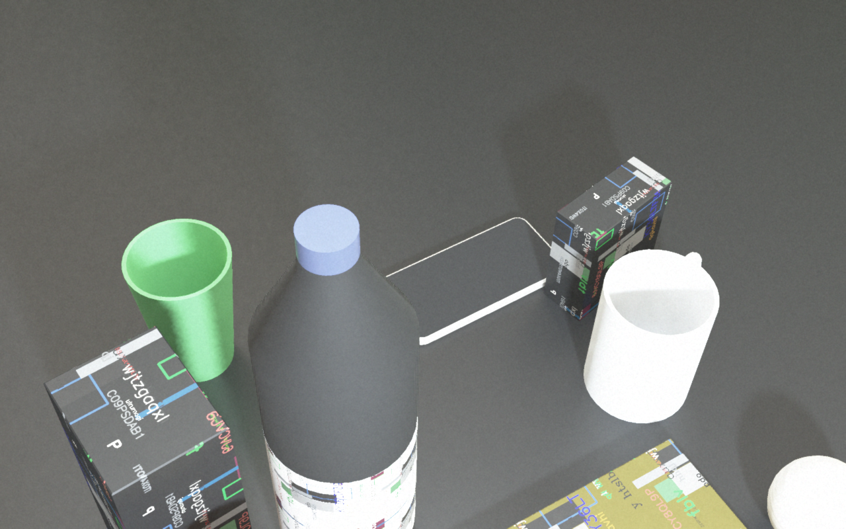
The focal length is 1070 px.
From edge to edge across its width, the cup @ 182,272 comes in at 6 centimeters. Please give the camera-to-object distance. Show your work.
Actual span ≈ 6.0 cm (given)
Edges: (145, 319), (232, 278)
Apparent span = √((232 - 145)² + (319 - 278)²) = 96 px
Depth = focal length · actual span / apparent span = 1070 · 6.0 / 96 = 66.9 cm
